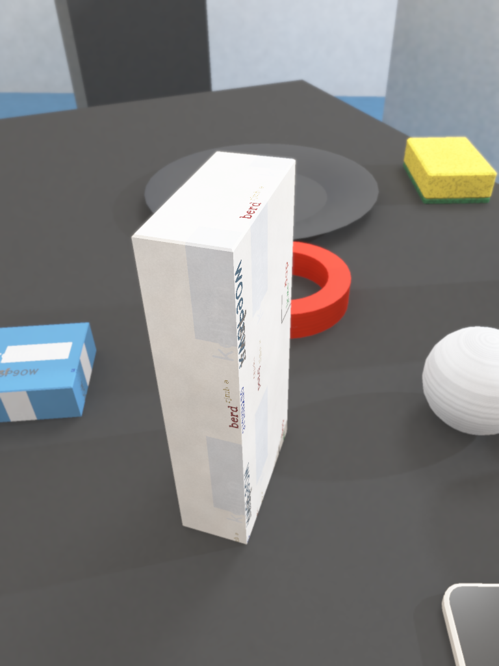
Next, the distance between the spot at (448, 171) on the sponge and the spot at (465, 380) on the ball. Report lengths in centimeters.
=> 35.5 cm
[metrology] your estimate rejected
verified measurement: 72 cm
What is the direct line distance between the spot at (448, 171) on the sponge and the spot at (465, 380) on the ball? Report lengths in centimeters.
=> 72 cm
